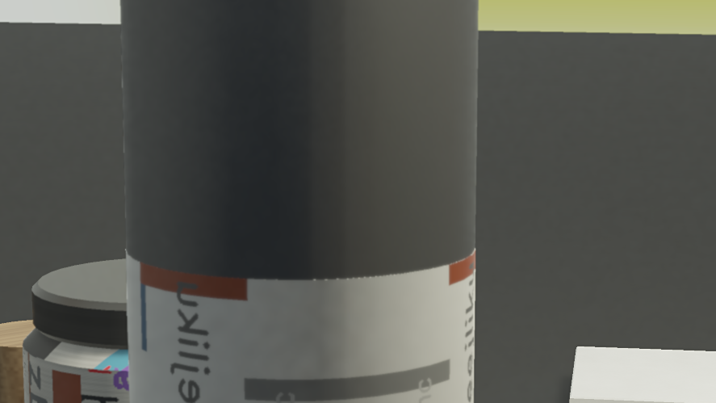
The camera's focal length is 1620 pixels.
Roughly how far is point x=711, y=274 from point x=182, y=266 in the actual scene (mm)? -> 854 mm.
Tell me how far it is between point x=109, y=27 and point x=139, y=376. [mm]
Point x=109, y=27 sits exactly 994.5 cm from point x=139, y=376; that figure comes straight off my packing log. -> 9945 mm.
